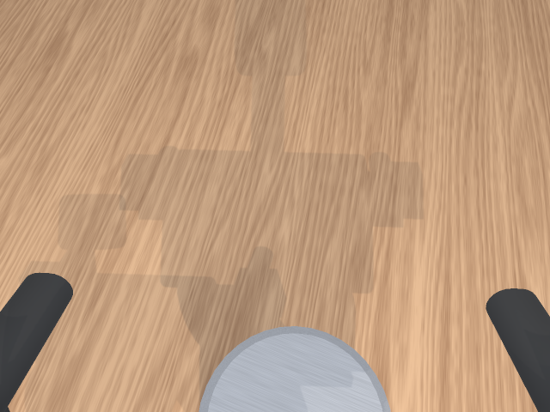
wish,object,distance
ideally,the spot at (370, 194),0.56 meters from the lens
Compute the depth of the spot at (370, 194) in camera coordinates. ~0.349 meters
